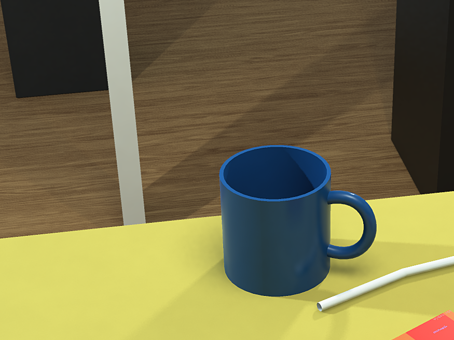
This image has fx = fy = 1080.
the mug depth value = 792 millimetres
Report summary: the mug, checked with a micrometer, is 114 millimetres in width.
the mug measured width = 114 millimetres
